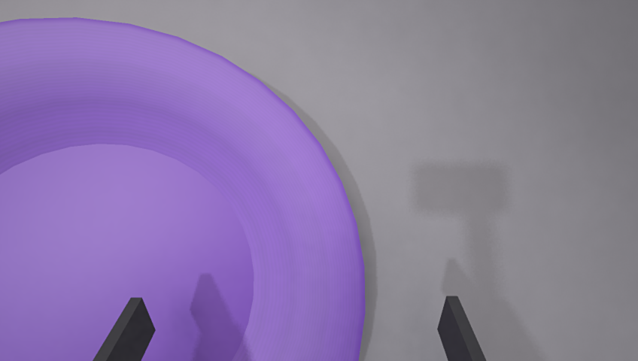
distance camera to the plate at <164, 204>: 15.4 cm.
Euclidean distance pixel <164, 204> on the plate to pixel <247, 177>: 4 cm.
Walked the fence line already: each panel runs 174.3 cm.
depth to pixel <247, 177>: 15.9 cm.
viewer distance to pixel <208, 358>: 14.9 cm.
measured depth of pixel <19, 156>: 14.3 cm.
